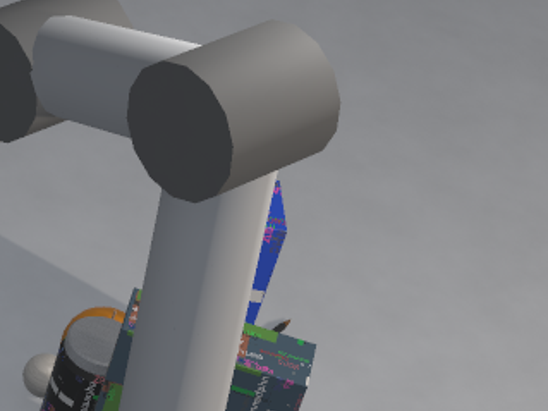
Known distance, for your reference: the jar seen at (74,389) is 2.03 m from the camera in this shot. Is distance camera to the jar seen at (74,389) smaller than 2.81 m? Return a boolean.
True
